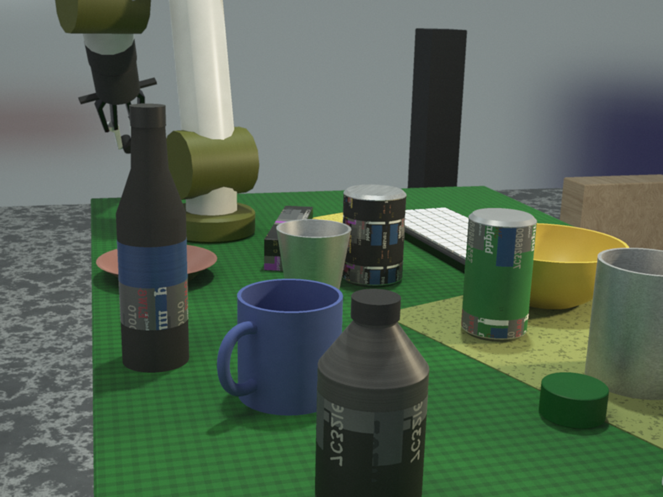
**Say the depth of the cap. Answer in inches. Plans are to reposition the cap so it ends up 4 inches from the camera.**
about 56 inches

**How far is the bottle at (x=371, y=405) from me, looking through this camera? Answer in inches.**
about 19.4 inches

